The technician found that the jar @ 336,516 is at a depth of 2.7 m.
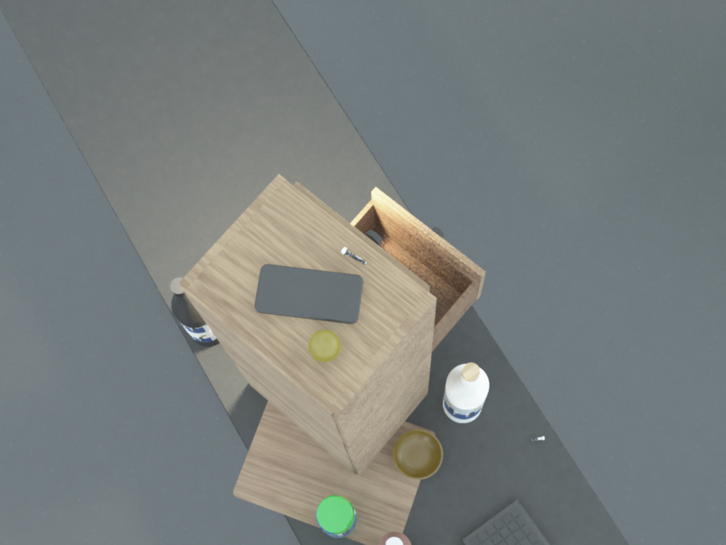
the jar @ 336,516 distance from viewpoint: 2.7 m
